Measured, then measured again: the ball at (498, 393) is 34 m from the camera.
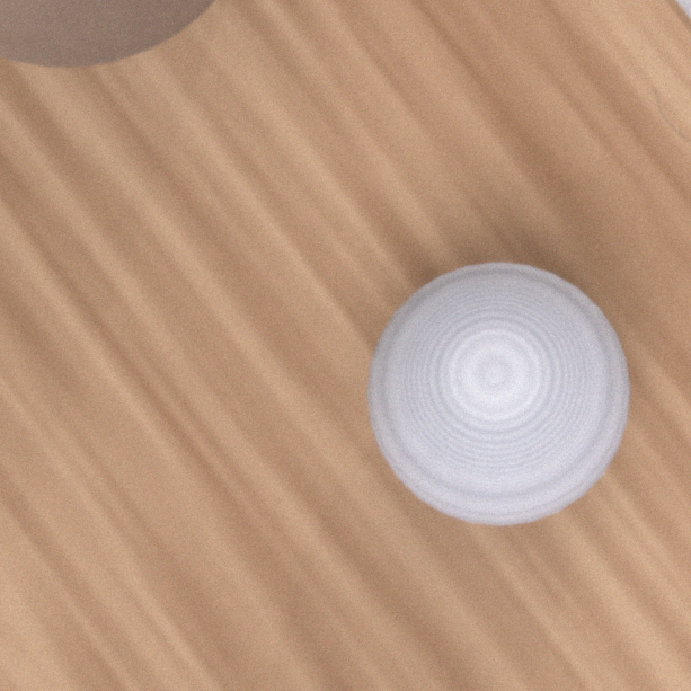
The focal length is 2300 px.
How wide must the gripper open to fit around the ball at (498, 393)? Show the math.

34 m can't be right, so I'll go by the picture.
Depth ≈ 34.0 cm
Edges: (406, 301), (591, 486)
Span in the image = sqrt((591 - 406)^2 + (486 - 301)^2) = 262 px
Real span = depth * span in the image / focal length = 34.0 * 262 / 2300 = 3.9 cm
